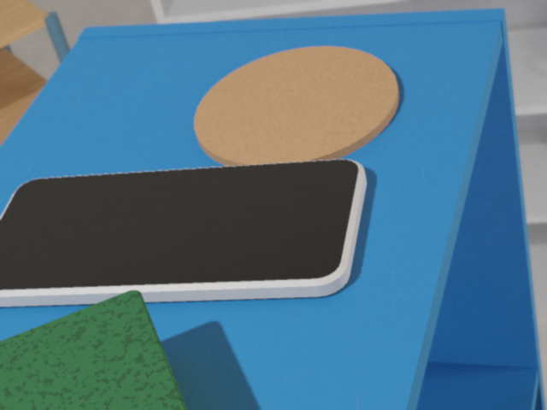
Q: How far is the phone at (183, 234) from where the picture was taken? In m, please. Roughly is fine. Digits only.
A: 0.44
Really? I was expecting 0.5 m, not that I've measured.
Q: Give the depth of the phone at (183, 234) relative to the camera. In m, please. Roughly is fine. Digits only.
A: 0.44
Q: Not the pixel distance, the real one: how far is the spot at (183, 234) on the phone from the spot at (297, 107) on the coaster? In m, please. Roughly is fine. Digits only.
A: 0.09
